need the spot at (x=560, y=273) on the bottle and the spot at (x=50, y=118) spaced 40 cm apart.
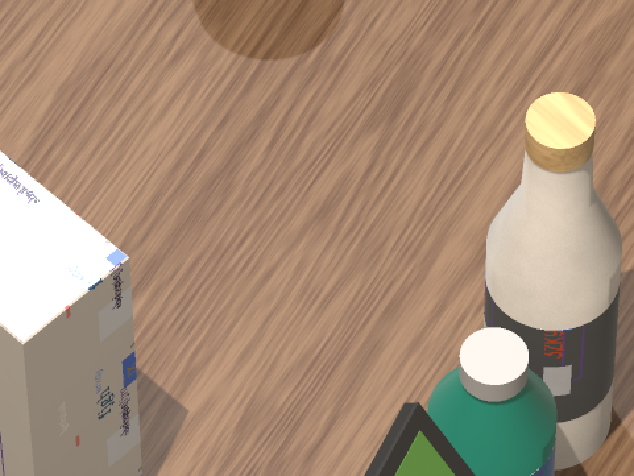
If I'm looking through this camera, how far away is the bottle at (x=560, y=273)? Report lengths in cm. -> 245 cm.
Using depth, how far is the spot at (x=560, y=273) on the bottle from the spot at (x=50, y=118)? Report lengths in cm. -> 34 cm.
